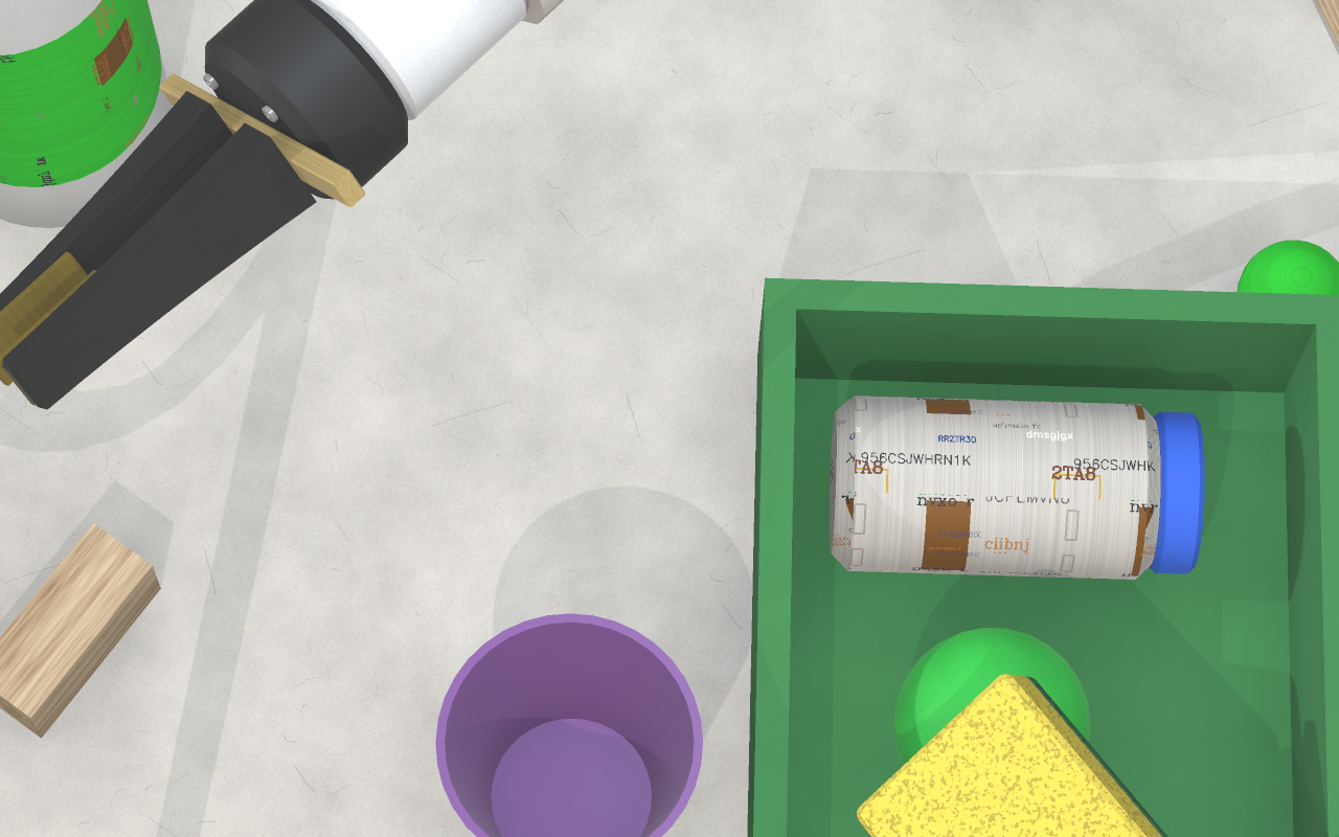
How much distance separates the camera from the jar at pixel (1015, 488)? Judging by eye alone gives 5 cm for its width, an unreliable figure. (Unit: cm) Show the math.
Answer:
Real span ≈ 6.0 cm
Endpoints: (1014, 576), (1019, 401)
Apparent span = sqrt((1019 - 1014)^2 + (576 - 401)^2) = 175 px
Focal length ≈ 4180 px
Depth = focal length * real span / apparent span = 4180 * 6.0 / 175 = 143.3 cm
